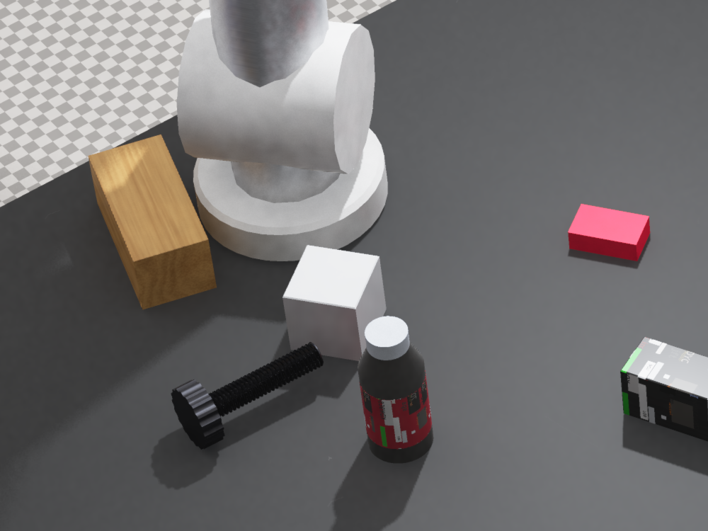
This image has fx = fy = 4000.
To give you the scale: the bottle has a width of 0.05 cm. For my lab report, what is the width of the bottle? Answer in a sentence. That 0.05 cm doesn't fit this picture. I'd estimate 0.05 m.
